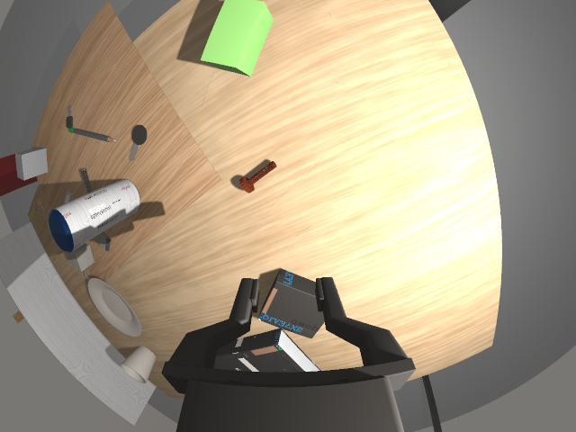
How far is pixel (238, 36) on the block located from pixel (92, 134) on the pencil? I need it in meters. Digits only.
0.273
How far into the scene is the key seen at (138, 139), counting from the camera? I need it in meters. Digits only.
0.261
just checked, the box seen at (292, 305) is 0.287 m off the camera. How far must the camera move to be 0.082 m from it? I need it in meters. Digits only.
0.205
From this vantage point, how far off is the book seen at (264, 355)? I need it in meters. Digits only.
0.331
